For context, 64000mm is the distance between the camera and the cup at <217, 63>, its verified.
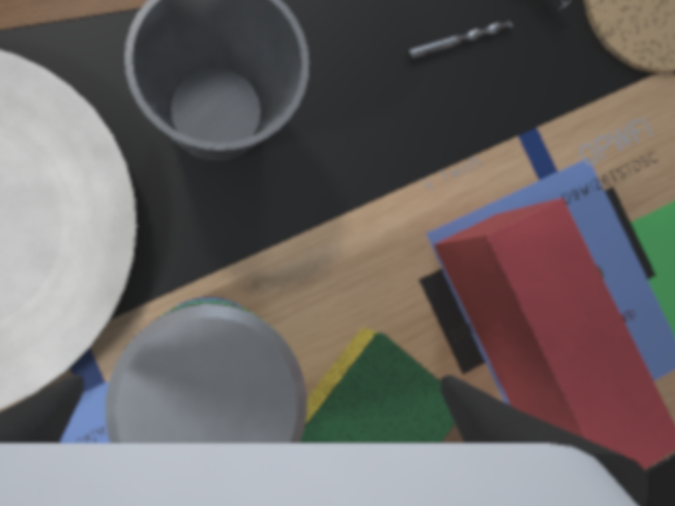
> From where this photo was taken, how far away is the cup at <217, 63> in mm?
64000mm can't be right. It looks like about 303mm.
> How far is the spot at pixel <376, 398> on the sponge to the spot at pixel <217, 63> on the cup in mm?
194mm
